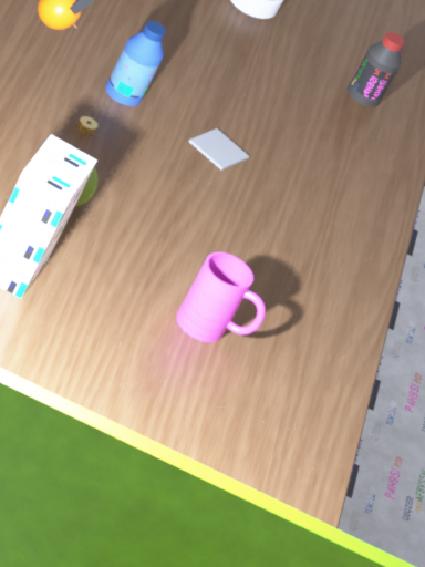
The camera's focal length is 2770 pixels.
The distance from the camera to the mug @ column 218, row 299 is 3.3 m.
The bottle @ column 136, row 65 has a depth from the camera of 3.6 m.
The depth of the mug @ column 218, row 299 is 3.3 m.
